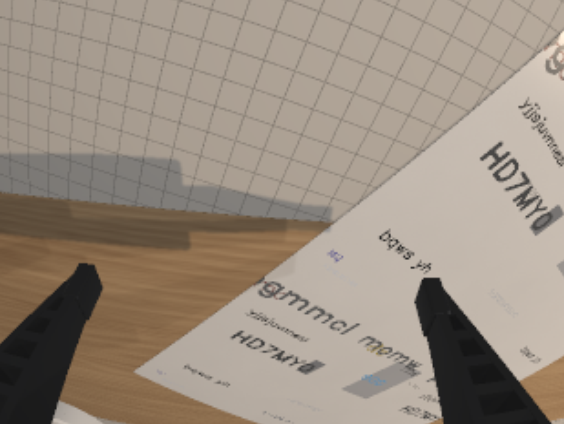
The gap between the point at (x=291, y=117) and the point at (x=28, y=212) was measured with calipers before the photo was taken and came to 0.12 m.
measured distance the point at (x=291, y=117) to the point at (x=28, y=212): 0.12 m
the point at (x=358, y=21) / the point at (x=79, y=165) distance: 0.108 m
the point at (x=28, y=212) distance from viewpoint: 0.151 m
